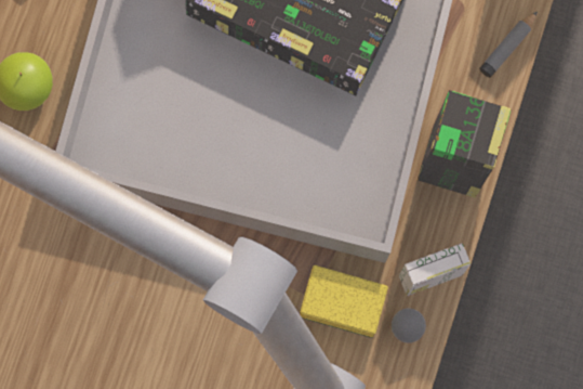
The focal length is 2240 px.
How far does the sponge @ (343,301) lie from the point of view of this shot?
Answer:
approximately 2.58 meters
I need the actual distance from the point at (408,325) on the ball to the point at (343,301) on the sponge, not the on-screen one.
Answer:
approximately 0.08 meters
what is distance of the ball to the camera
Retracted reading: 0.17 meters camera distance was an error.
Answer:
approximately 2.58 meters
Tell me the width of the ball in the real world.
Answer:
approximately 0.04 meters
